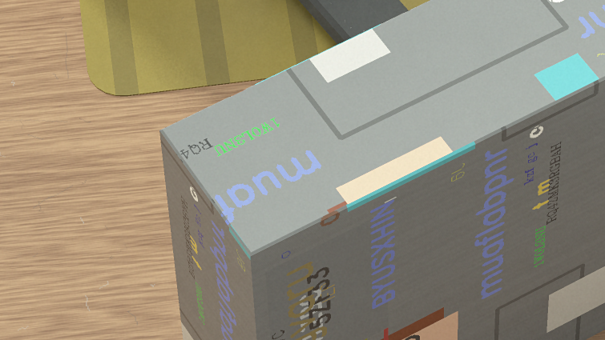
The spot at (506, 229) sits 1.05 meters from the camera.
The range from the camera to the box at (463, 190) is 1.02 meters.
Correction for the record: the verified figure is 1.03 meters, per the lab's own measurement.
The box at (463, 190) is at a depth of 1.03 meters.
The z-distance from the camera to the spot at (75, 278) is 1.18 meters.
